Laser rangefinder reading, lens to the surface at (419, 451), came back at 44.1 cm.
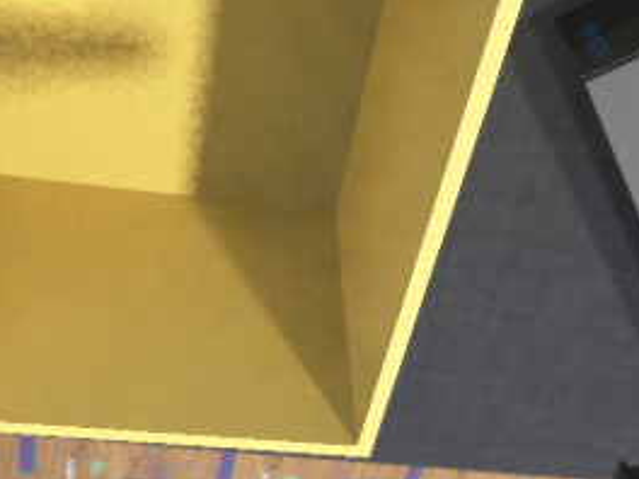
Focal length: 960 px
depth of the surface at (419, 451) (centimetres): 44.1
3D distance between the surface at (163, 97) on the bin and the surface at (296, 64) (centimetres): 4.4
